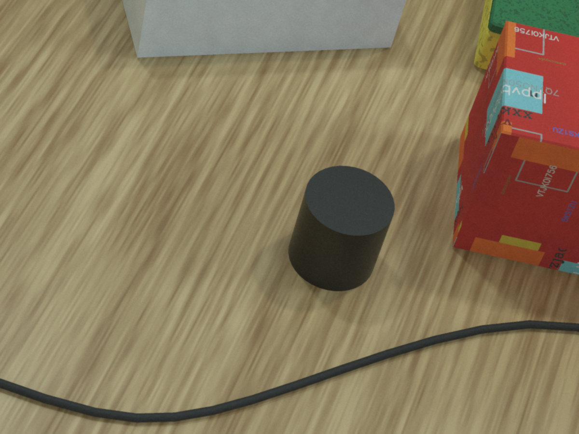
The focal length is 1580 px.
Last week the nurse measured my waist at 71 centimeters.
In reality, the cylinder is 3.6 centimeters wide.
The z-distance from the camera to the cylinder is 62.4 centimeters.
